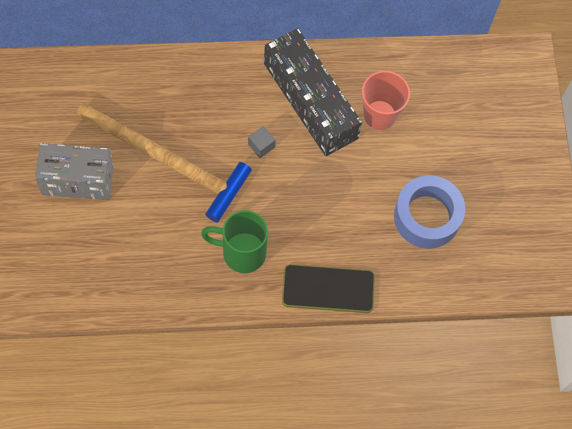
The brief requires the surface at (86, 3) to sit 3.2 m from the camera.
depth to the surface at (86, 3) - 2.54 m
